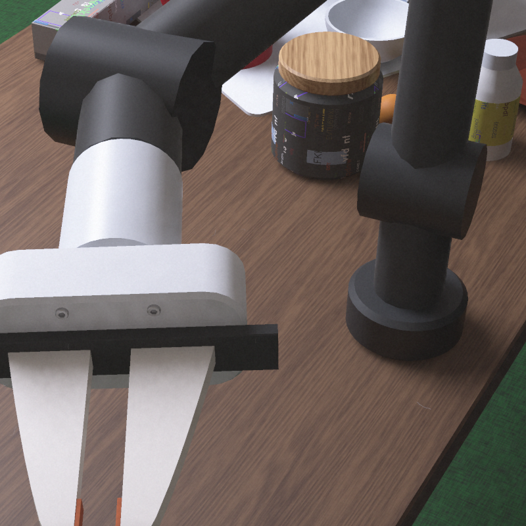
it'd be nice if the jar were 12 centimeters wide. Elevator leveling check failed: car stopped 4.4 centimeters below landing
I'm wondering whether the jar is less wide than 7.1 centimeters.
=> Nope.
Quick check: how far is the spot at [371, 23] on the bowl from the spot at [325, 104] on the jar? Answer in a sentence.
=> My estimate is 26.3 centimeters.
